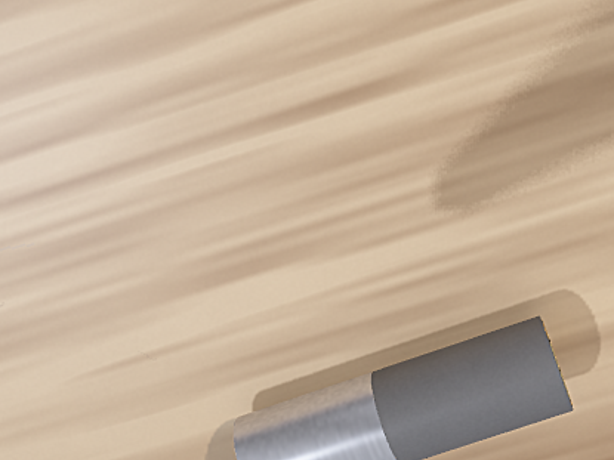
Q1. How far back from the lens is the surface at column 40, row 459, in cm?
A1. 25

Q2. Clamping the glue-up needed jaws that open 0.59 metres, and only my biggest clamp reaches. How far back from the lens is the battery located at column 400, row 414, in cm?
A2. 21.8

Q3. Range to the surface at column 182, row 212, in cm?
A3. 22.8

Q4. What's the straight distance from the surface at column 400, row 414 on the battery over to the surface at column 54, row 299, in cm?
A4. 8

